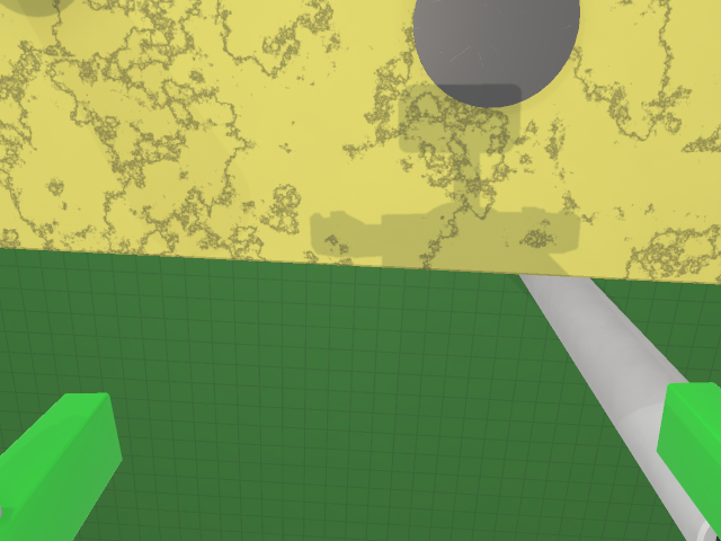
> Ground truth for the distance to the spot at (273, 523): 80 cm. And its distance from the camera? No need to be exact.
80 cm
